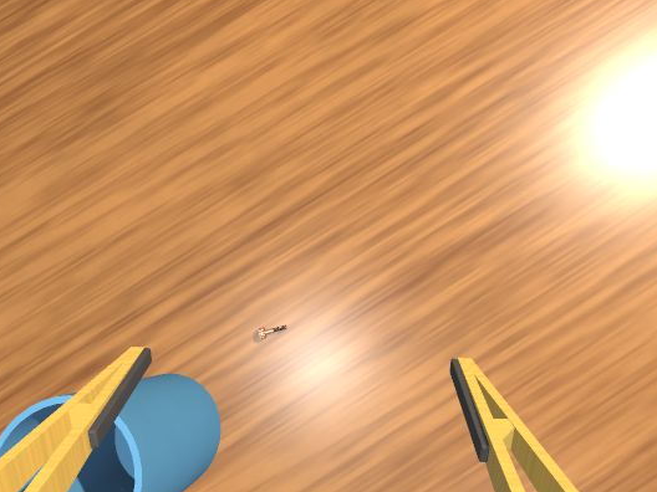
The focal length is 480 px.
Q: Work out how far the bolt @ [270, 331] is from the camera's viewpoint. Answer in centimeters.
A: 30.4
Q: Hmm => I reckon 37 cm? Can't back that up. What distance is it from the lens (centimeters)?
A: 30.4
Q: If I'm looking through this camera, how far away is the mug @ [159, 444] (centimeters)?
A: 22.1
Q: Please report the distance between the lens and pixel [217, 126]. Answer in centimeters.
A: 33.7
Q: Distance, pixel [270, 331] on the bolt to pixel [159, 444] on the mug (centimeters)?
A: 9.9
